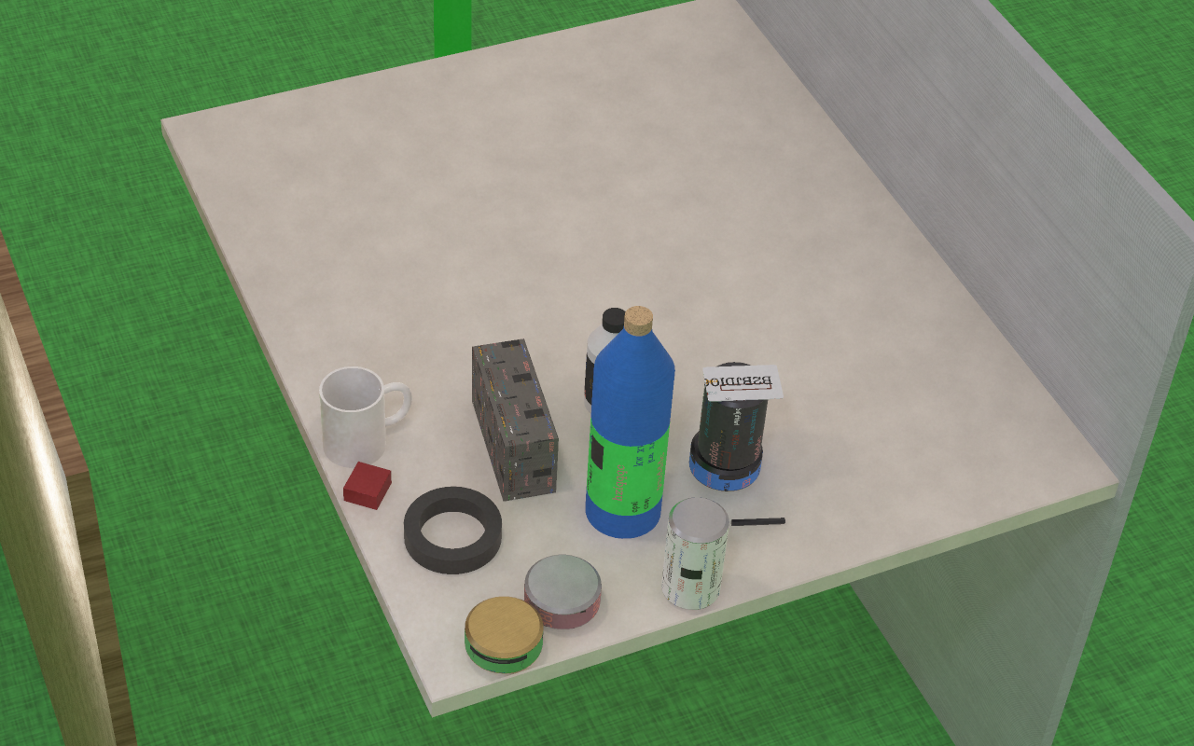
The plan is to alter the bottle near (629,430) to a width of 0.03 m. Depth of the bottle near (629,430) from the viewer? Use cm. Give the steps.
Real size: about 8.6 cm
Endpoints: (591, 418), (669, 426)
Size in the image = sqrt((669 - 591)^2 + (426 - 418)^2) = 78 px
Focal length: about 2180 px
Depth = focal length * real size / size in the image = 2180 * 8.6 / 78 = 240.4 cm
